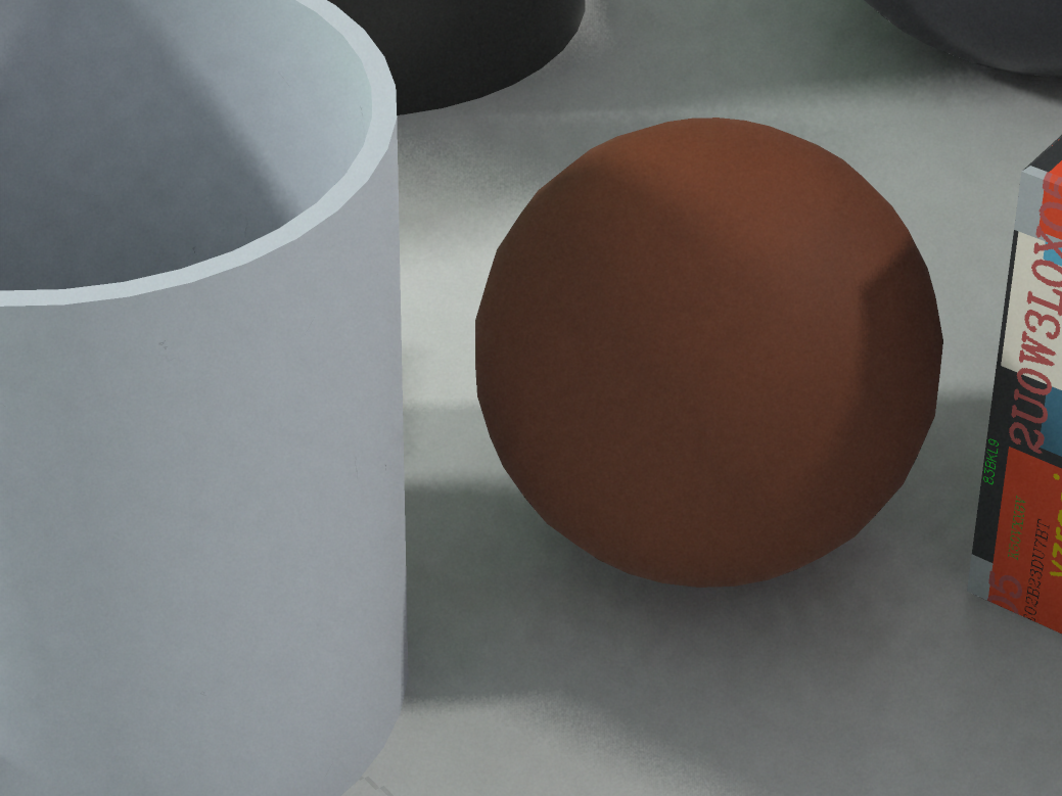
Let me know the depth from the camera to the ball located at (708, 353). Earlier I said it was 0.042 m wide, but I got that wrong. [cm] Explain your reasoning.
True size ~ 6.5 cm
Edge pixels: (475, 352), (941, 352)
Size in pixels = 941 - 475 = 466 px
Focal length ~ 2990 px
Depth = focal length * true size / size in pixels = 2990 * 6.5 / 466 = 41.7 cm
